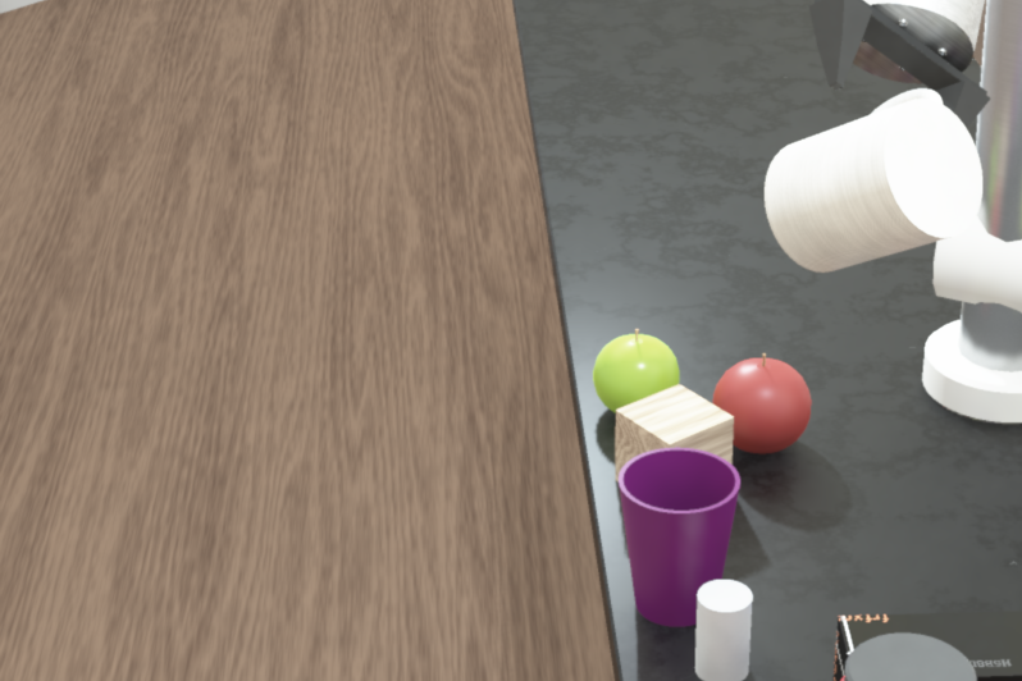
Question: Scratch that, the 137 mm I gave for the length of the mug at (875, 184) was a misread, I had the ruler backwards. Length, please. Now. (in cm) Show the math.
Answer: Depth: about 110.9 cm
Endpoints: (769, 217), (974, 149)
Size in the image = sqrt((974 - 769)^2 + (217 - 149)^2) = 216 px
Focal length: about 1960 px
True size = depth * size in the image / focal length = 110.9 * 216 / 1960 = 12.2 cm
